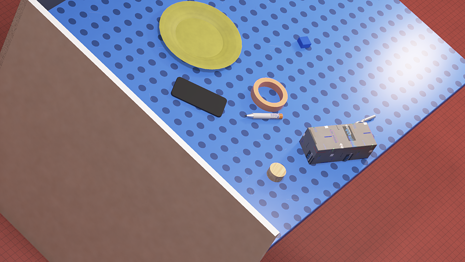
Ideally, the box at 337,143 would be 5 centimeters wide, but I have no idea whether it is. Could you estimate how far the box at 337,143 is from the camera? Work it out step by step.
Actual size ≈ 10.1 cm
Opposite edges: (336, 125), (339, 161)
Size in pixels = sqrt((339 - 336)^2 + (161 - 125)^2) = 36 px
Focal length ≈ 1670 px
Depth = focal length * actual size / size in pixels = 1670 * 10.1 / 36 = 468.5 cm
